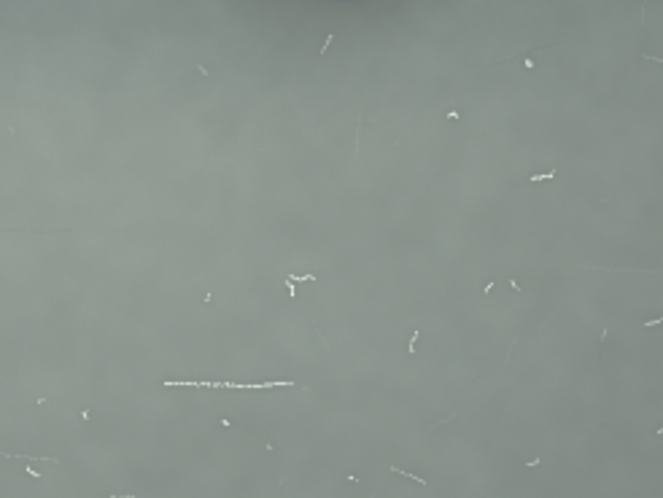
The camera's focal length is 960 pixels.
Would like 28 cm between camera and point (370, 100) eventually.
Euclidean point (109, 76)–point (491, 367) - 16.5 cm.
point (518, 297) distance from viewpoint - 33 cm.
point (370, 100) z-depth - 29.3 cm.
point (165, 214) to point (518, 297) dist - 12.2 cm.
